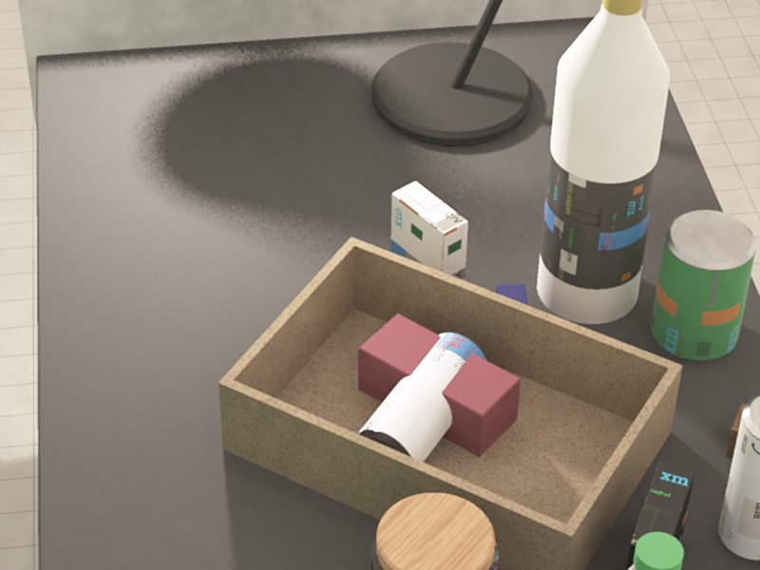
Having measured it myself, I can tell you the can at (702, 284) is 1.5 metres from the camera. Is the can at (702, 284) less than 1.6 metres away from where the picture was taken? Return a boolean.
True
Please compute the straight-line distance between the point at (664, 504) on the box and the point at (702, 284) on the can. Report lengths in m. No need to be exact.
Around 0.2 metres
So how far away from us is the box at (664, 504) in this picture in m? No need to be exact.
Around 1.3 metres
